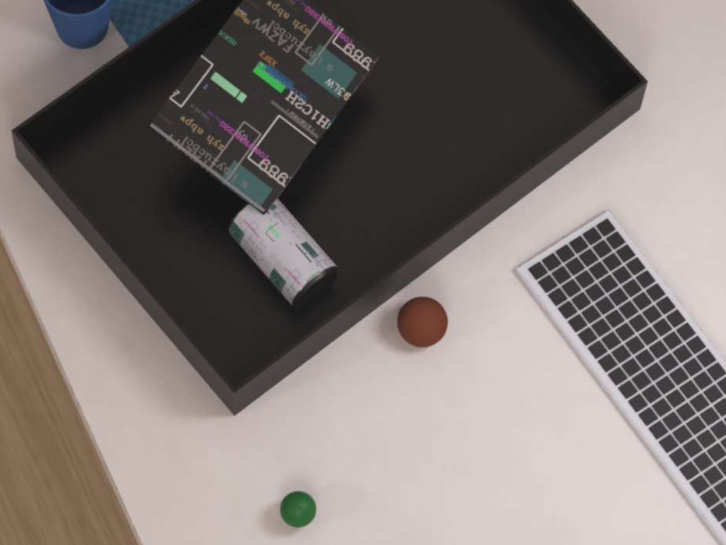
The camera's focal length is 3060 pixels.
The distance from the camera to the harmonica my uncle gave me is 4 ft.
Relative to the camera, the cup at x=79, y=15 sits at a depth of 11.3 ft.
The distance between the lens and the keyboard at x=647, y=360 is 11.2 ft.
